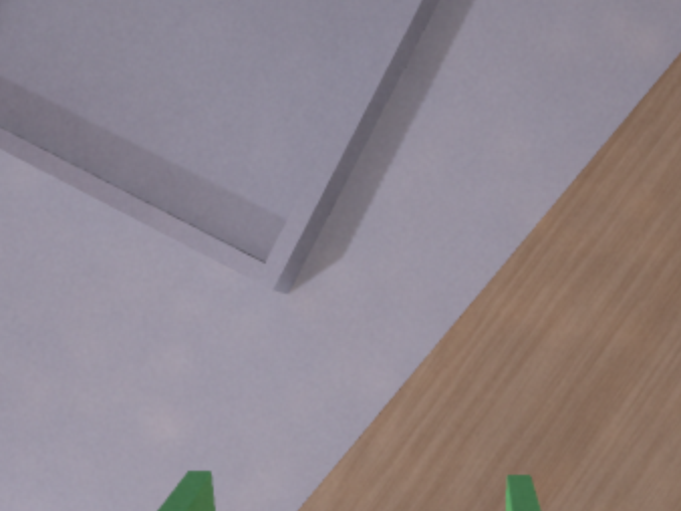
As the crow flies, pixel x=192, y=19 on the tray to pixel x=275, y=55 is 3.6 cm.
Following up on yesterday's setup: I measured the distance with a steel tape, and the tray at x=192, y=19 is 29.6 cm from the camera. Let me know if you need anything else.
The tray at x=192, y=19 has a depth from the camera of 29.6 cm.
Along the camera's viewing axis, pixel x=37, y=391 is 29.4 cm out.
